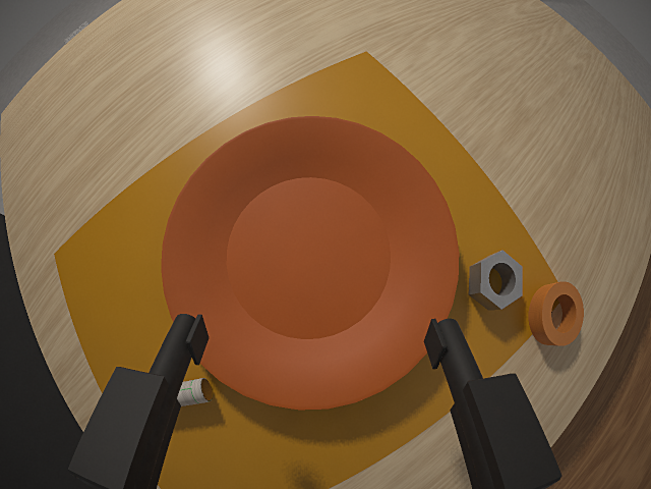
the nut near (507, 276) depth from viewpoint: 8 inches.
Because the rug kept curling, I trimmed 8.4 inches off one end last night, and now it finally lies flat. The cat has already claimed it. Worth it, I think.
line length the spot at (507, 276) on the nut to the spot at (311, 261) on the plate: 6 inches.
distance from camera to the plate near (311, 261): 8.4 inches.
